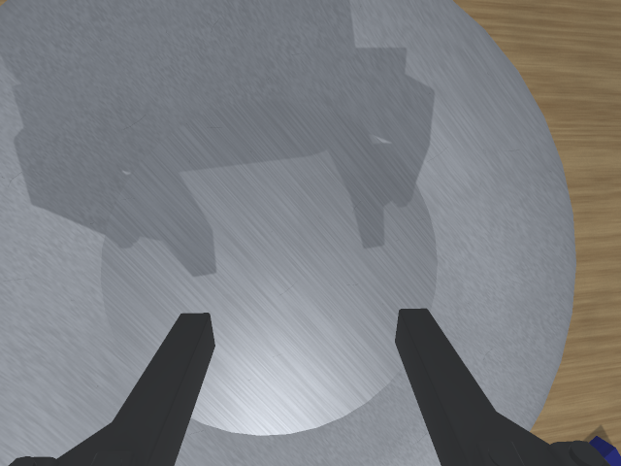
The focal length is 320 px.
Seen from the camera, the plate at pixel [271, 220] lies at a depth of 13 cm.
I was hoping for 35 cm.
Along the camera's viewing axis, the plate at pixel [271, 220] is 13 cm out.
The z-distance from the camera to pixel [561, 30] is 15.5 cm.
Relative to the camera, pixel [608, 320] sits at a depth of 16.7 cm.
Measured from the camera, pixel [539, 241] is 13.5 cm away.
